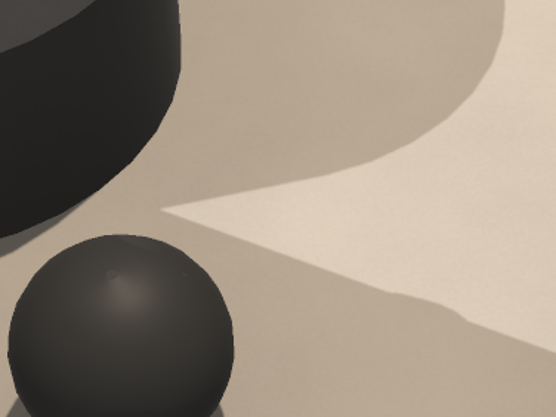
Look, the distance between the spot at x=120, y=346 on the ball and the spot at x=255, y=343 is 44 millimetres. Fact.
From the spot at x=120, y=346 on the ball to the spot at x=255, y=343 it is 44 millimetres.
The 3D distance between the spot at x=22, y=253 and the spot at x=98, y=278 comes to 53 millimetres.
